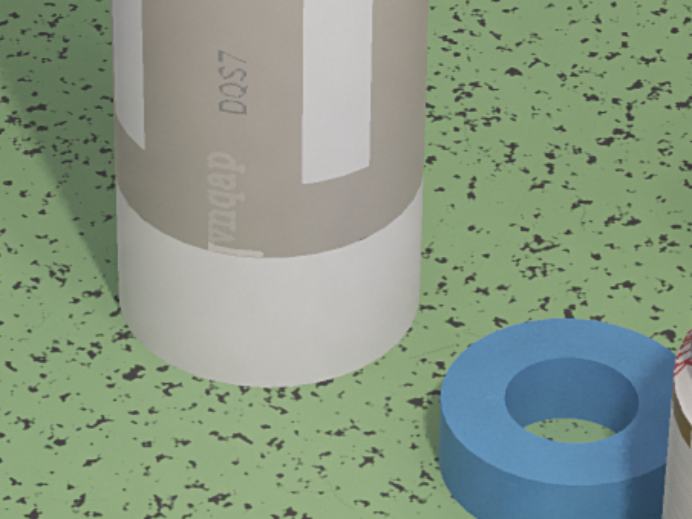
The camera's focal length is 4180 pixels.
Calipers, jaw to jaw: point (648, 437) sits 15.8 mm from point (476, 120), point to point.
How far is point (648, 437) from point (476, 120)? Roughly 15.8 centimeters. The 15.8 mm figure must have the wrong number or unit.
